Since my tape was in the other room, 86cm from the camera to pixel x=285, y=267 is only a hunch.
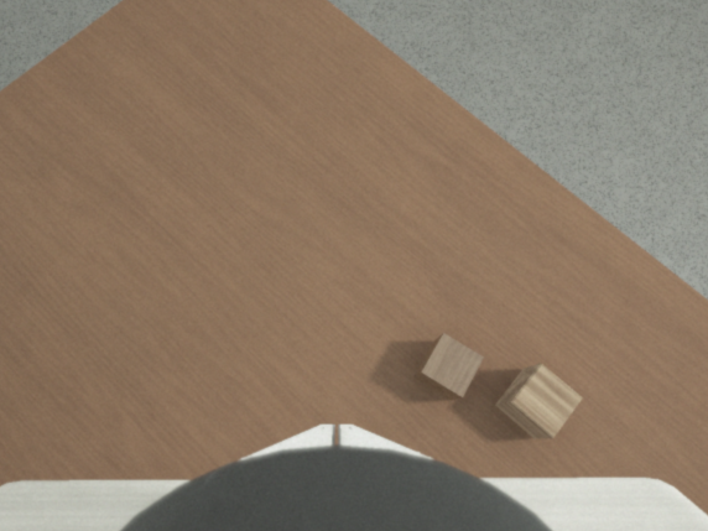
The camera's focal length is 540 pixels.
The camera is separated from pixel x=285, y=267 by 43cm.
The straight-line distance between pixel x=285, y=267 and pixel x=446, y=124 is 19.2cm.
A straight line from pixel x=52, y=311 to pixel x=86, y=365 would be 5.1cm long.
